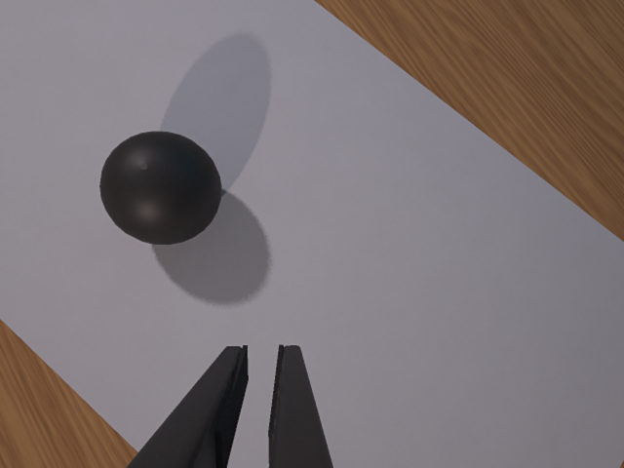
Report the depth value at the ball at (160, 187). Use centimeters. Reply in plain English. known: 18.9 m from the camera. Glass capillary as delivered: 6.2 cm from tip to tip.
I think there's been a mix-up: it looks like 18.9 cm, not 18.9 m.
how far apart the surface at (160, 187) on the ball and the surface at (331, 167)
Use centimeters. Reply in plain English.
Approximately 12.4 cm.
